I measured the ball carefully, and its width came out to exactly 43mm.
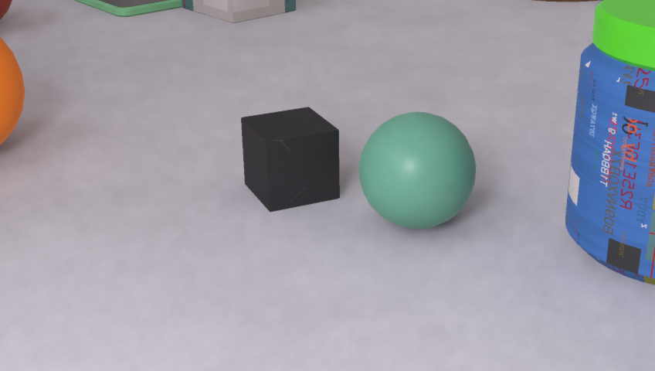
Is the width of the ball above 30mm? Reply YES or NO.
YES
